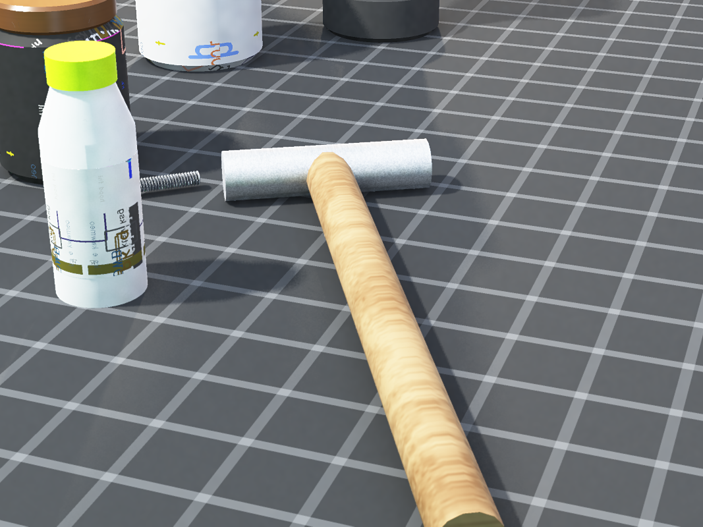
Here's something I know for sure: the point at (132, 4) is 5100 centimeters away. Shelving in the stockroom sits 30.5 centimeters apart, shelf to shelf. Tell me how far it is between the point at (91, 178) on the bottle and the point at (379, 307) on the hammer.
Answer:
13.8 centimeters
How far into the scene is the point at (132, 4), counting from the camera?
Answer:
I think there's been a mix-up: it looks like 106.5 centimeters, not 5100 centimeters.
